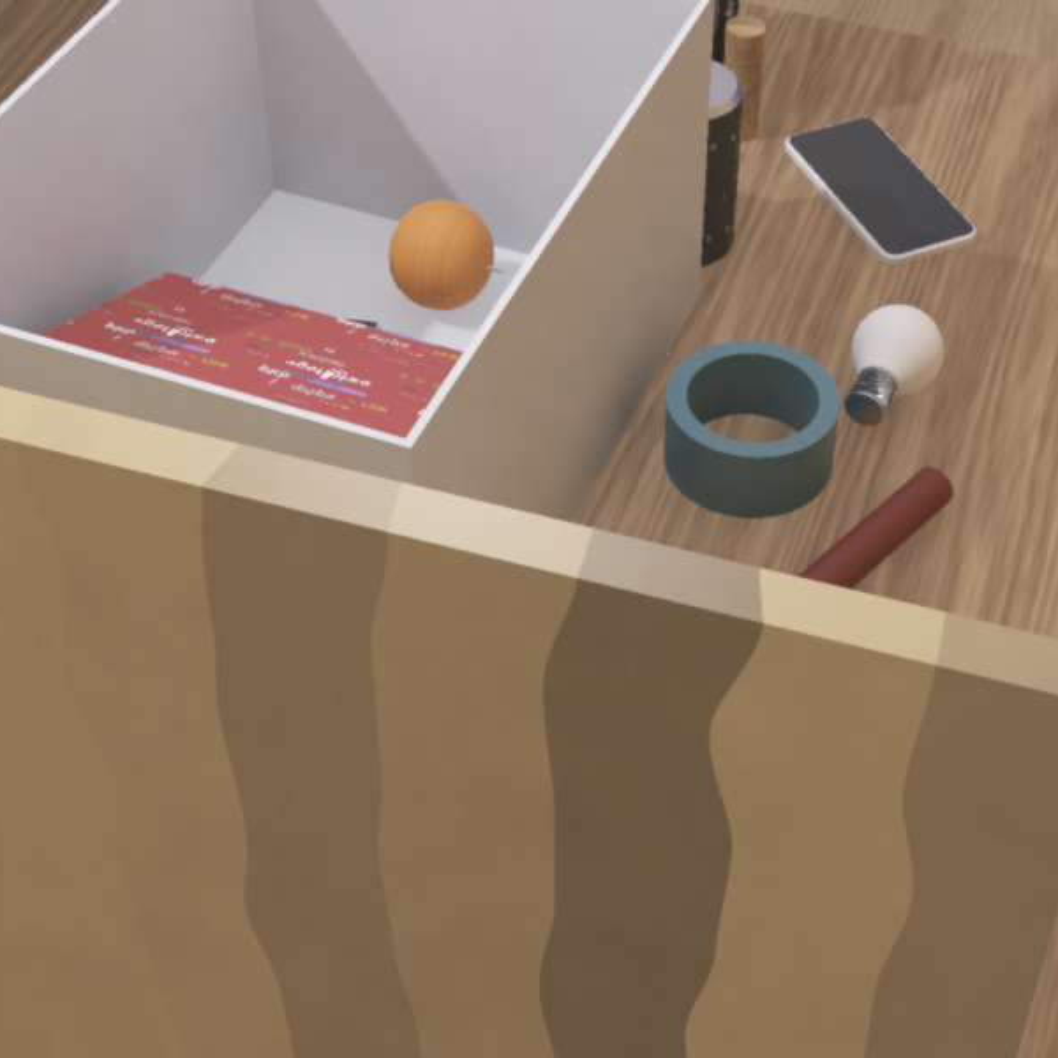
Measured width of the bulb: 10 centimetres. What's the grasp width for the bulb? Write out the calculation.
True span ~ 10.0 cm (your figure)
Answer: 10.0 cm
